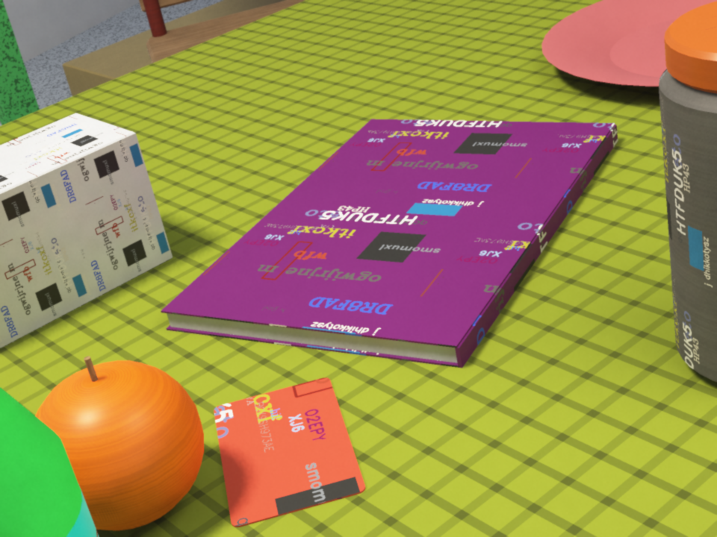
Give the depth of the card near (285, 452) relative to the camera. Close to 48.5 cm.
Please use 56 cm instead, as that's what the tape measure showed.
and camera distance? It's 56 cm away.
